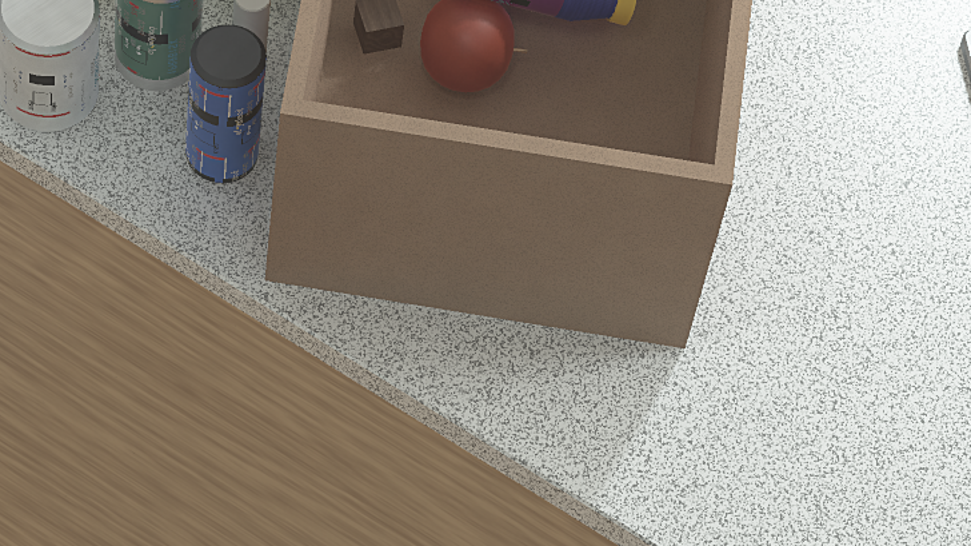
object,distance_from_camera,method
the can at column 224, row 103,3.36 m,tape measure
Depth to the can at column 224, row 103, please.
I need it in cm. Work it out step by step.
Distance = 336.0 cm (given)
So the depth is 336.0 cm.
